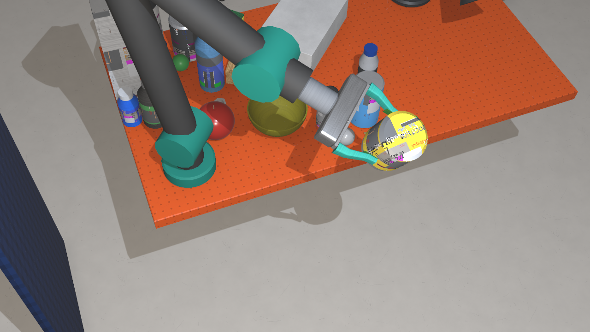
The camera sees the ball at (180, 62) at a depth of 1599 mm.
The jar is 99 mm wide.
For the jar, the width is 99 mm.
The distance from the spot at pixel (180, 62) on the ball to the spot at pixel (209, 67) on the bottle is 108 mm.
